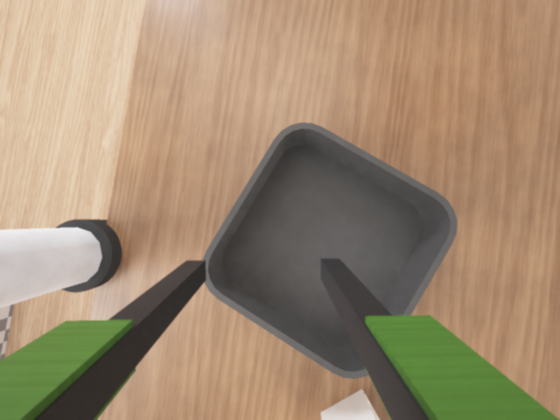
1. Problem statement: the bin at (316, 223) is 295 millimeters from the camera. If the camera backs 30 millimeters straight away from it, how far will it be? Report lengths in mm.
325 millimeters
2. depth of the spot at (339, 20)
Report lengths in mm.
311 millimeters
